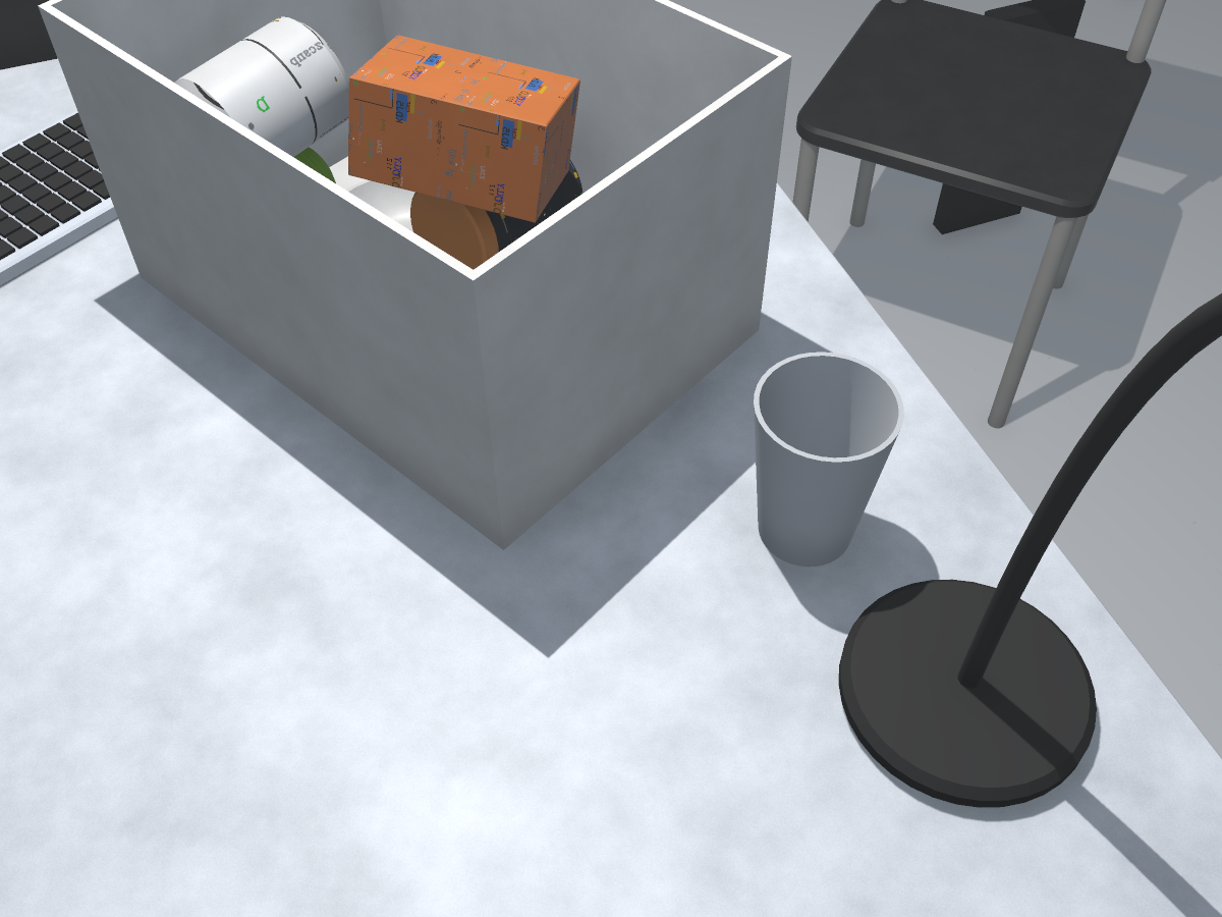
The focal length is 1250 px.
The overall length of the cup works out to 0.128 metres.
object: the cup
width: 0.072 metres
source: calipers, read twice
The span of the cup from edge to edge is 0.072 metres.
